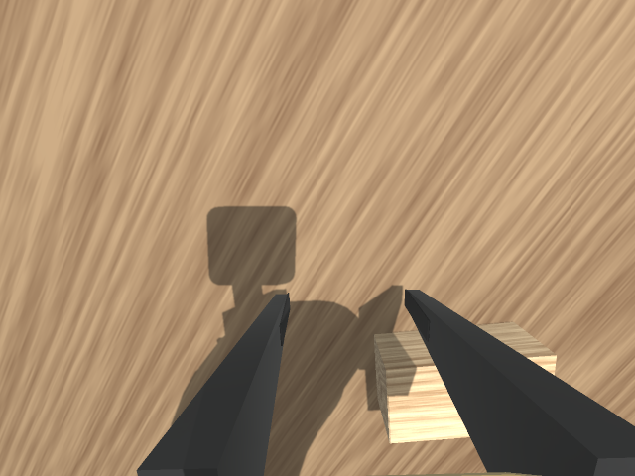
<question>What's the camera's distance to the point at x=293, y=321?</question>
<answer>around 0.154 metres</answer>
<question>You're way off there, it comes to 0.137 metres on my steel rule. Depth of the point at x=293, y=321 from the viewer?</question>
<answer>0.137 metres</answer>
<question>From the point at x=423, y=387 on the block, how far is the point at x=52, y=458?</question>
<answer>around 0.209 metres</answer>
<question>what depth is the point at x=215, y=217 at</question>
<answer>around 0.125 metres</answer>
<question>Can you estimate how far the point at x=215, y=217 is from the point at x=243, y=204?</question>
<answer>around 0.014 metres</answer>
